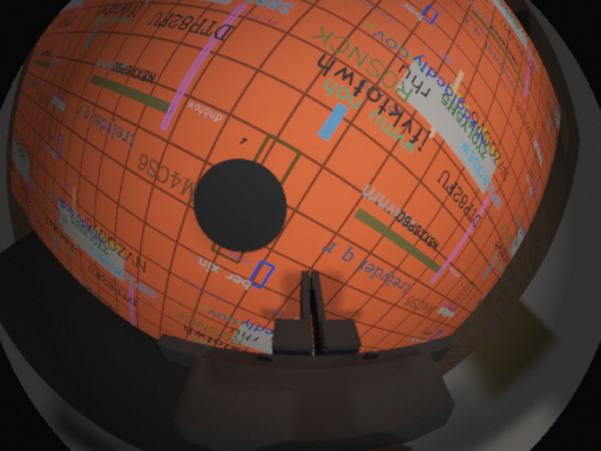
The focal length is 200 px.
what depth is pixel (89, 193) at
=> Around 159 millimetres
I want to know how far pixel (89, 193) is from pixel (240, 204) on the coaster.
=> Around 230 millimetres
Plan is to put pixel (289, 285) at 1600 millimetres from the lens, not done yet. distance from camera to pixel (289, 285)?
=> Around 222 millimetres
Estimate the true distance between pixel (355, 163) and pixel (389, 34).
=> Around 152 millimetres
